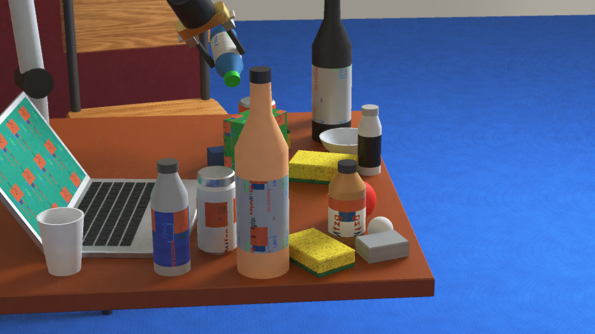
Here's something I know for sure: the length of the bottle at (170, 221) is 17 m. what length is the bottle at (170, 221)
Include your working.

17 m can't be right, so I'll go by the picture.
Distance from the camera ≈ 162.3 cm
Endpoints: (167, 158), (172, 275)
Span in the image = sqrt((172 - 167)^2 + (275 - 158)^2) = 117 px
Focal length ≈ 1140 px
Actual span = distance from the camera * span in the image / focal length = 162.3 * 117 / 1140 = 16.7 cm
